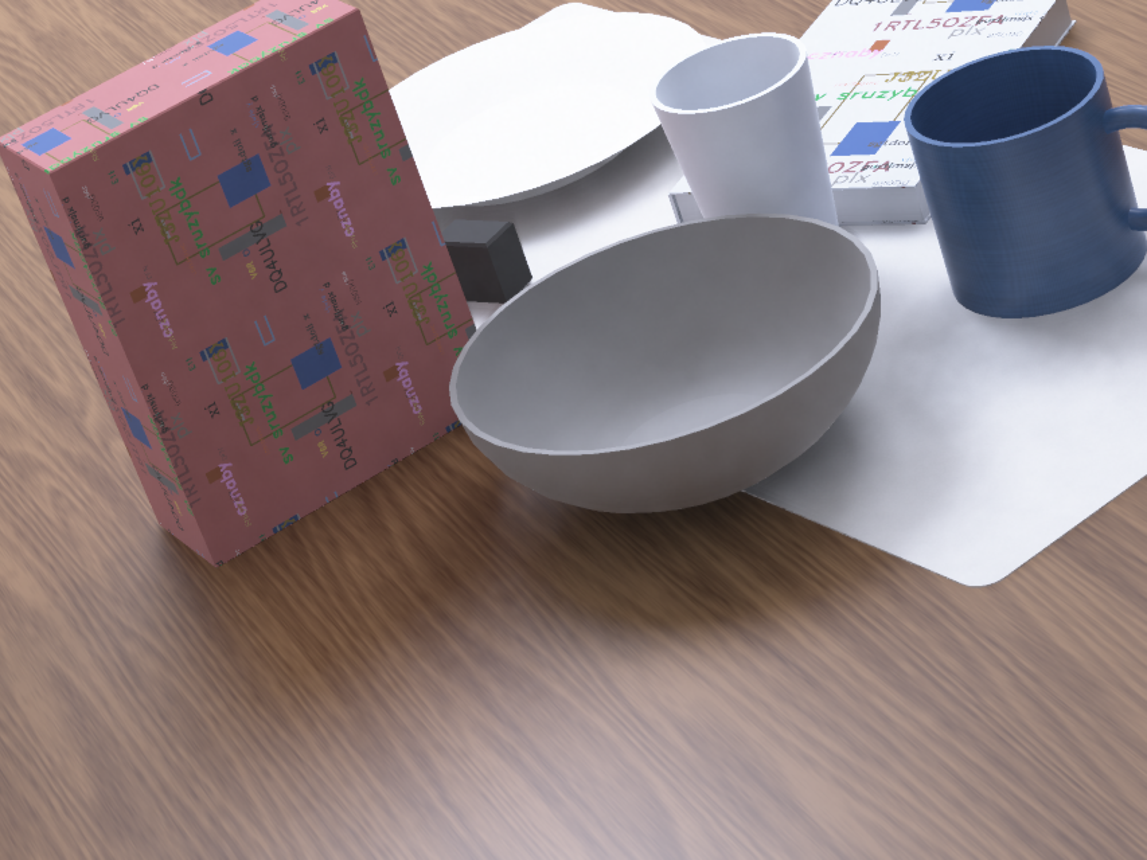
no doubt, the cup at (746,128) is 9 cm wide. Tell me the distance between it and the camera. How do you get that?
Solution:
Actual span ≈ 9.0 cm (your figure)
Opposite edges: (674, 152), (819, 125)
Span in pixels = √((819 − 674)² + (152 − 125)²) = 147 px
Focal length ≈ 3500 px
Distance = focal length × actual span ÷ span in pixels = 3500 × 9.0 ÷ 147 = 214.3 cm
